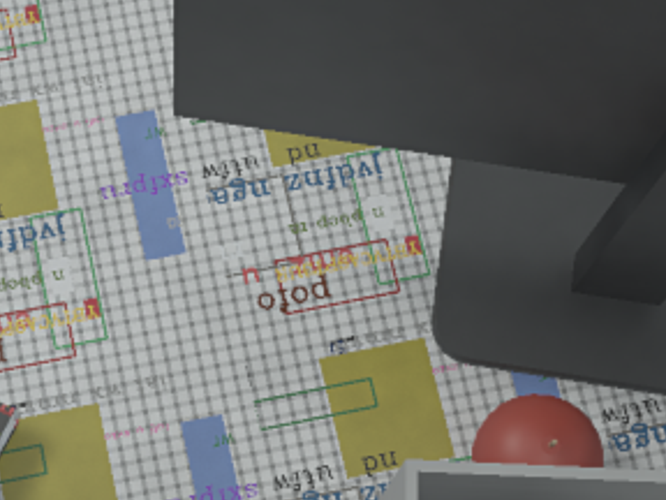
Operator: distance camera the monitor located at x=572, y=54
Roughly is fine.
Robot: Somewhere near 0.79 m.
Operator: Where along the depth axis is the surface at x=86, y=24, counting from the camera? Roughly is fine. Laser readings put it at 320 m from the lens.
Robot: About 1.07 m, going by the photo. Is 320 m a typo?
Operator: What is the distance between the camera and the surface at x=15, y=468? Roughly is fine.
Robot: Depth: 0.96 m.
